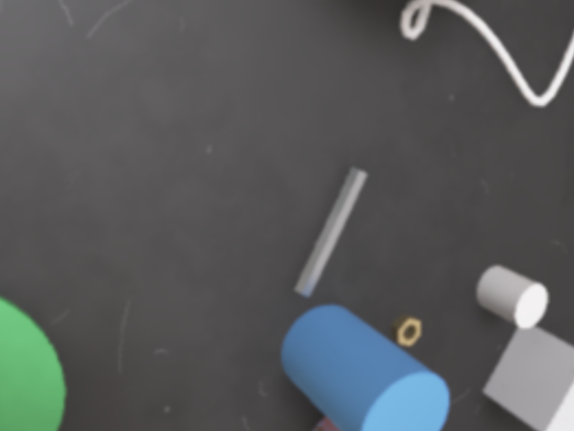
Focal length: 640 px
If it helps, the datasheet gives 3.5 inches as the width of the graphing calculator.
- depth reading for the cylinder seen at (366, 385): 9.1 inches
